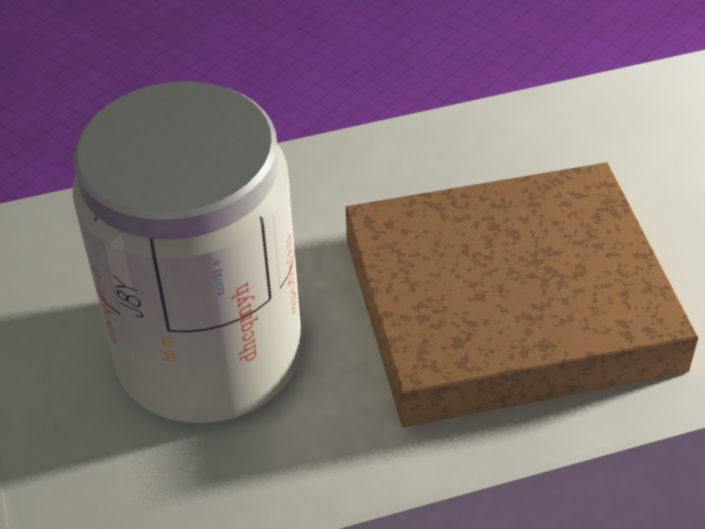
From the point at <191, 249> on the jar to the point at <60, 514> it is 14.3 centimeters.
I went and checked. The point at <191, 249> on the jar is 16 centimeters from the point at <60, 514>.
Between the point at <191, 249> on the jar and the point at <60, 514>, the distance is 16 centimeters.
